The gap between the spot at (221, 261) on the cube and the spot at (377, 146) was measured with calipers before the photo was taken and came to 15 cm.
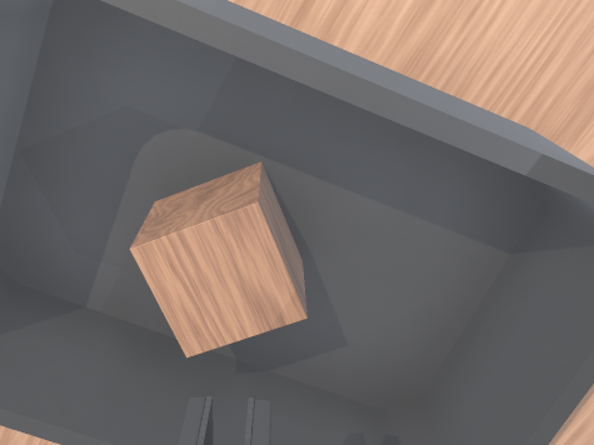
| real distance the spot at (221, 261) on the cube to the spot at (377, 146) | 15 cm |
